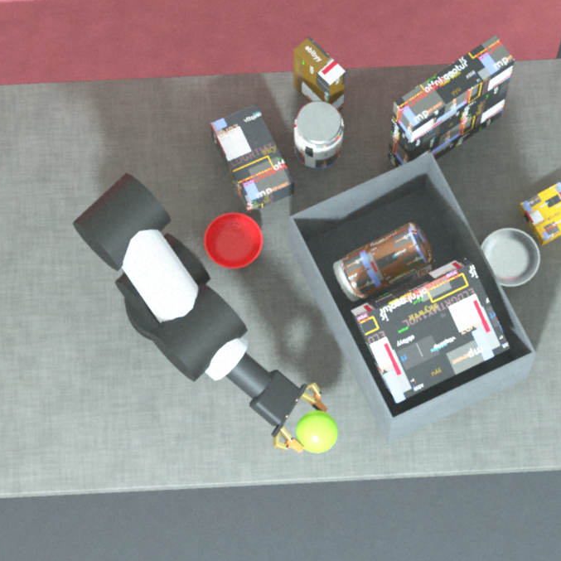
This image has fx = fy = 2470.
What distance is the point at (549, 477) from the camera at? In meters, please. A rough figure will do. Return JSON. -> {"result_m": 4.8}
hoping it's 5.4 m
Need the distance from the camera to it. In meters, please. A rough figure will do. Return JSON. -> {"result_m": 4.8}
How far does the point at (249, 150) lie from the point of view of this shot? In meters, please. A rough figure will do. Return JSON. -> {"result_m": 4.2}
